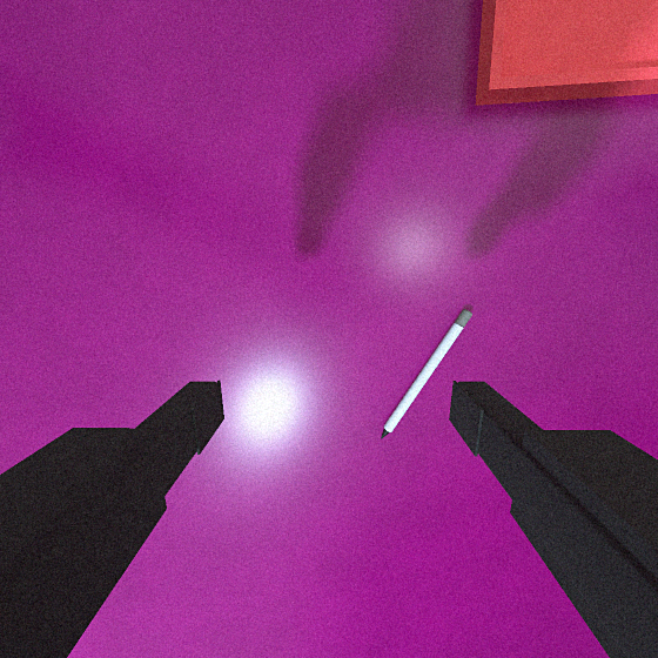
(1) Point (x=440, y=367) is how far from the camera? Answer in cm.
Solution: ~22.9 cm
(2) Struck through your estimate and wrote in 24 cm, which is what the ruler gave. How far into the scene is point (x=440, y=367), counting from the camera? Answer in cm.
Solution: 24 cm
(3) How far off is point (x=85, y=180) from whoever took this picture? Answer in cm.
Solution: ~21.6 cm
